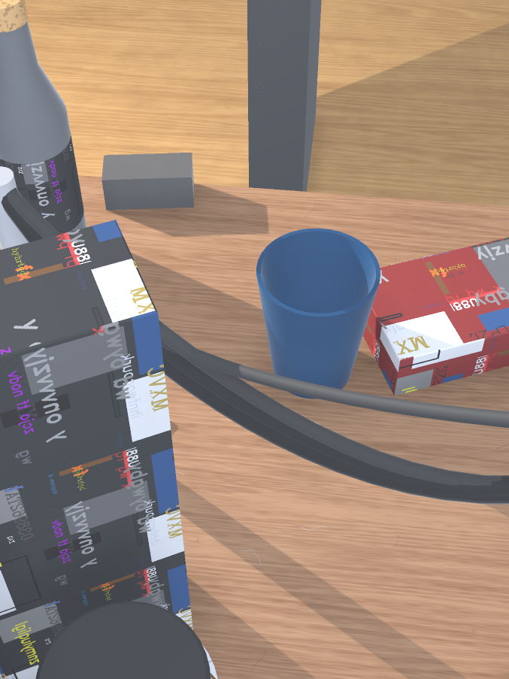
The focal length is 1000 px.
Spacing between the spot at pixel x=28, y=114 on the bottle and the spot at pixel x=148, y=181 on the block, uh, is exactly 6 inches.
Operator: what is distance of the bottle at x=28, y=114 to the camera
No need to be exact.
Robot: ~26 inches
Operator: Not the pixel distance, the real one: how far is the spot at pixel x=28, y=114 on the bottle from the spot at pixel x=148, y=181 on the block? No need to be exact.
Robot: 6 inches
